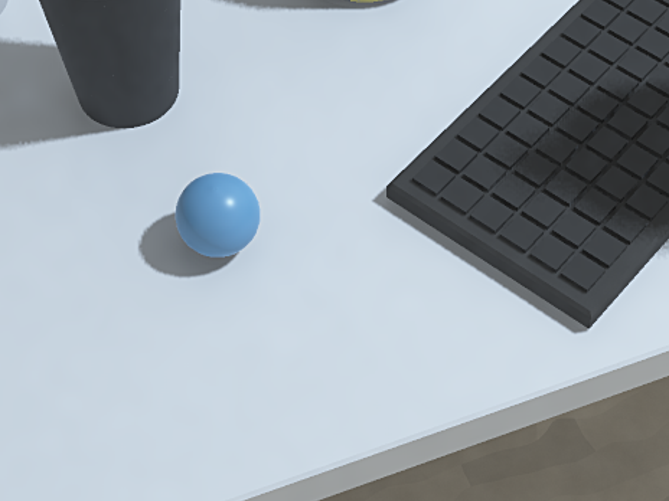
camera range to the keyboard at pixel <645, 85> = 91.2 centimetres
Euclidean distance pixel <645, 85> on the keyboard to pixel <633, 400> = 66.4 centimetres
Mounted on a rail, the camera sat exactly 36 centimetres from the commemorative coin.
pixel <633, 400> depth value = 152.9 centimetres
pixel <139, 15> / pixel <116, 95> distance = 6.6 centimetres
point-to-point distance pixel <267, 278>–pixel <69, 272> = 10 centimetres
